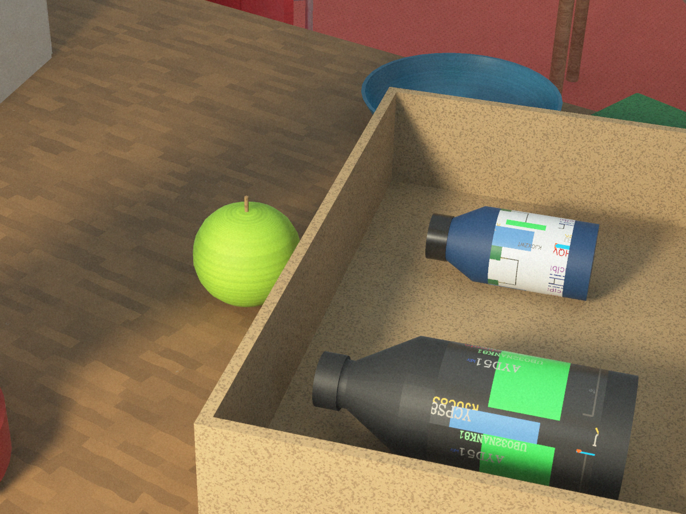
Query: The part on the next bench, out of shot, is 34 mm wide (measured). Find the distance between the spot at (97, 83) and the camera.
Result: 1040 mm
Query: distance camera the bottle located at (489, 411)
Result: 608 mm
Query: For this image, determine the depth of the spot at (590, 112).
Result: 1019 mm
